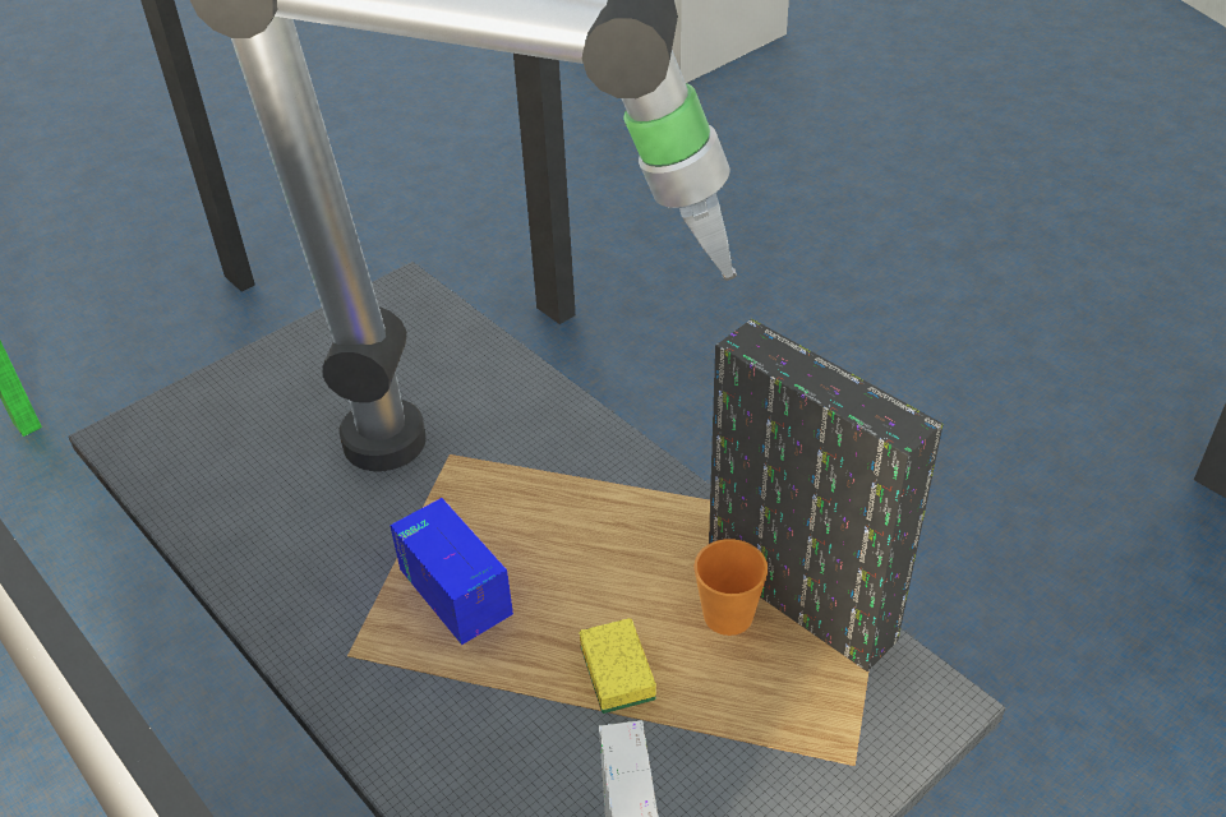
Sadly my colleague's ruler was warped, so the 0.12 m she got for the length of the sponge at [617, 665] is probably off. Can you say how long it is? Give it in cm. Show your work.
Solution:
Depth: about 126.8 cm
Opposite edges: (604, 624), (630, 705)
Size in pixels = sqrt((630 - 604)^2 + (705 - 624)^2) = 85 px
Focal length: about 1250 px
Physical size = depth * size in pixels / focal length = 126.8 * 85 / 1250 = 8.6 cm
